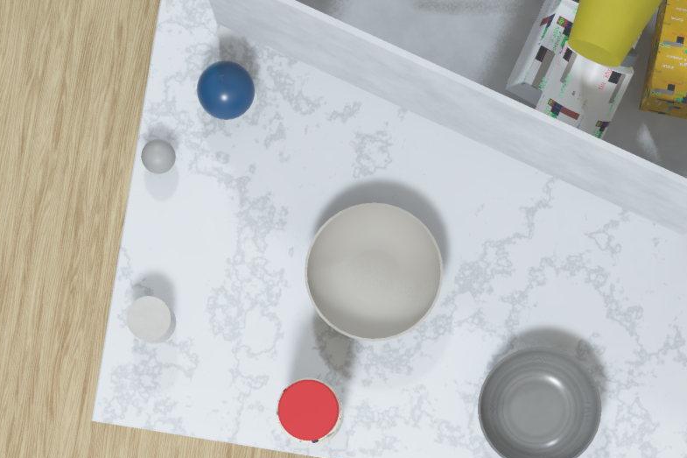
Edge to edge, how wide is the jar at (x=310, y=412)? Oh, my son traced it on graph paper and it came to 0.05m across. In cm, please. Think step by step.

Actual size = 5.0 cm (as stated)
So the width is 5.0 cm.
